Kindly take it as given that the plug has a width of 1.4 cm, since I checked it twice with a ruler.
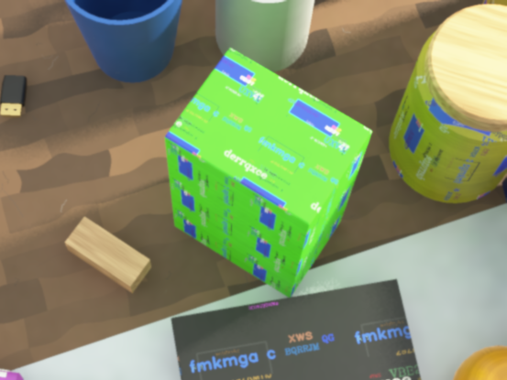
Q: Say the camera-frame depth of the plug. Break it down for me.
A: True span ≈ 1.4 cm, as given
Edges: (1, 94), (25, 97)
Span in the image = √((25 − 1)² + (97 − 94)²) = 24 px
Focal length ≈ 1060 px
Distance = focal length × true span / span in the image = 1060 × 1.4 / 24 = 61.8 cm
